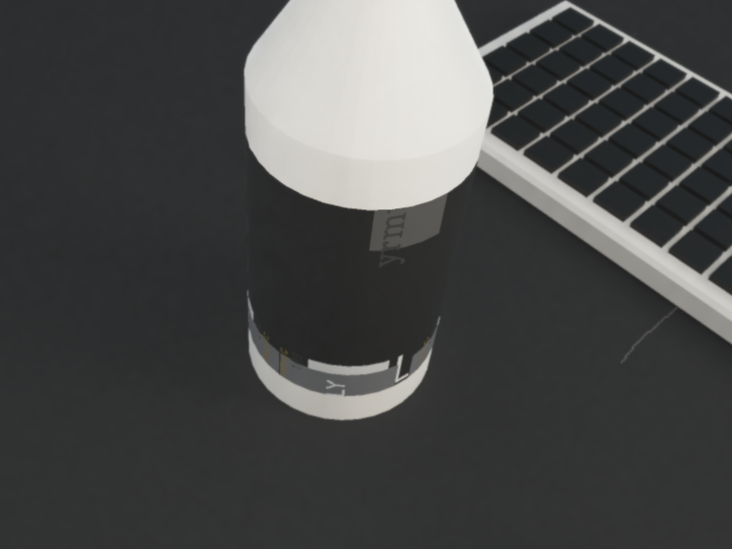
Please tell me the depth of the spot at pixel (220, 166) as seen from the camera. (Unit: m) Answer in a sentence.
The camera sees the spot at pixel (220, 166) at a depth of 0.391 meters.

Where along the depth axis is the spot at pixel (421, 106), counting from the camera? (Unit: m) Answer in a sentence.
The range from the camera to the spot at pixel (421, 106) is 0.22 meters.

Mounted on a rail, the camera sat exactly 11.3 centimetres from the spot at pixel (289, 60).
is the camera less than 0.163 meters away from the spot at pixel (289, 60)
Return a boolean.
true

